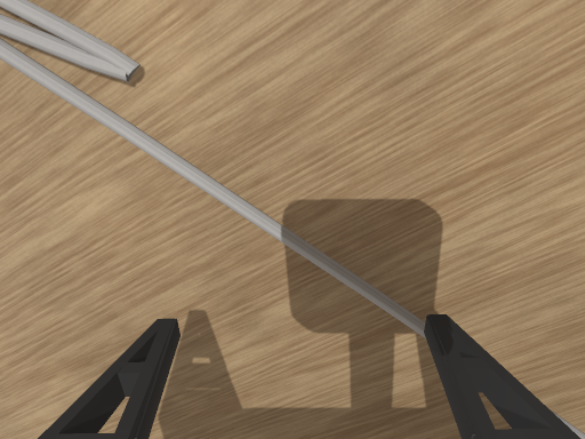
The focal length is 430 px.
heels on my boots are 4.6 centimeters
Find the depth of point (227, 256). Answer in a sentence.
The depth of point (227, 256) is 12.9 centimeters.
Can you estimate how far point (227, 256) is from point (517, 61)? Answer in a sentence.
The Euclidean distance from point (517, 61) to point (227, 256) measures 9.1 centimeters.
